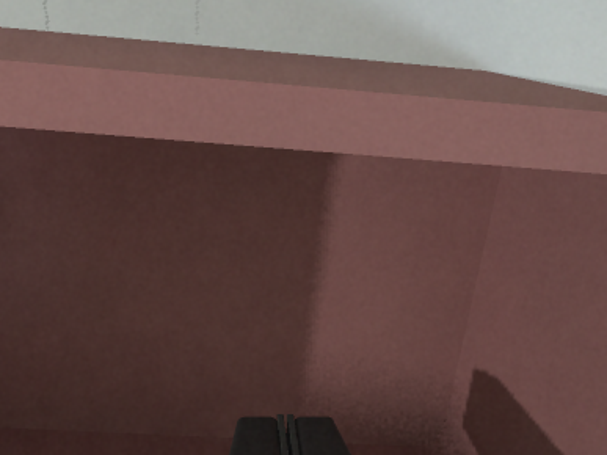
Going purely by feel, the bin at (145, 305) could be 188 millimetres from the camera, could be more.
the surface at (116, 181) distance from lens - 143 millimetres.
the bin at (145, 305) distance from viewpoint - 154 millimetres.
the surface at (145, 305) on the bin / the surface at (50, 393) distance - 35 millimetres.
